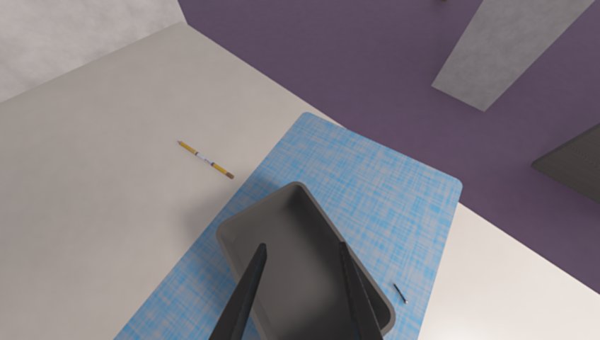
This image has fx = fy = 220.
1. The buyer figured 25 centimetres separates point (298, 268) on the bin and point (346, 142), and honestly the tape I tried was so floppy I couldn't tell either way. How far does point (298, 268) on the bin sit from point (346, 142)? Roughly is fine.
~23 centimetres
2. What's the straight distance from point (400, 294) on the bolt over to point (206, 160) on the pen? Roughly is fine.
approx 35 centimetres
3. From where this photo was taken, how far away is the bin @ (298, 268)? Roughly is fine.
It's 29 centimetres away.
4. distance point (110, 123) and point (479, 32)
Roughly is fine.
That's roughly 182 centimetres.
